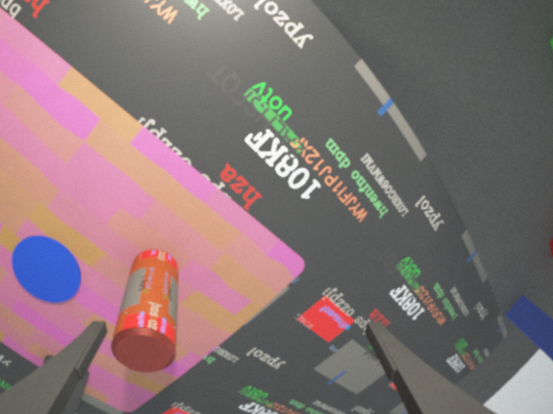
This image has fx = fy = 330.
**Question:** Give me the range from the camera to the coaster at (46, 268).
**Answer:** approximately 12.3 inches

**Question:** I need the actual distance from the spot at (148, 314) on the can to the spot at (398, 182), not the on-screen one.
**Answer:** approximately 12.2 inches

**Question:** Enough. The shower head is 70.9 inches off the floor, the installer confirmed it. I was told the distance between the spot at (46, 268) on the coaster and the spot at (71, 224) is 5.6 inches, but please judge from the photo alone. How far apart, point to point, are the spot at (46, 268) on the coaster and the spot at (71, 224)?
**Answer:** approximately 2.7 inches

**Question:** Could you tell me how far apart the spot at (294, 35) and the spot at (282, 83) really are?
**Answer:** approximately 2 inches

